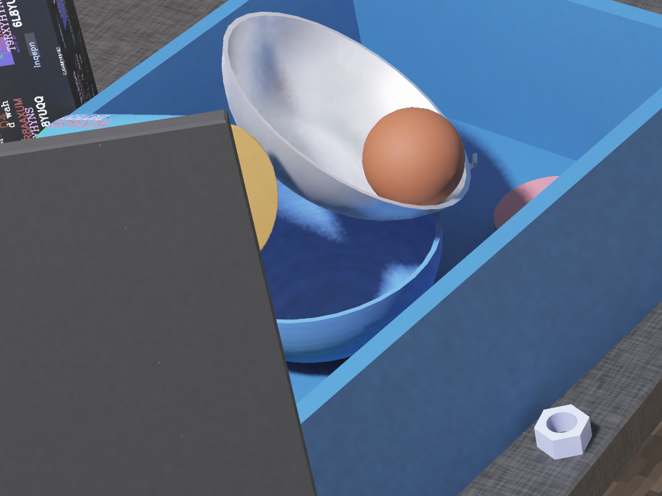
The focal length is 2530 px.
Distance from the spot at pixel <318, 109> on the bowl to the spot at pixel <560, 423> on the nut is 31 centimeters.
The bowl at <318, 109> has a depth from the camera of 183.1 centimeters.
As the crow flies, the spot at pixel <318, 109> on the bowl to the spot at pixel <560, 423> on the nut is 31 centimeters.
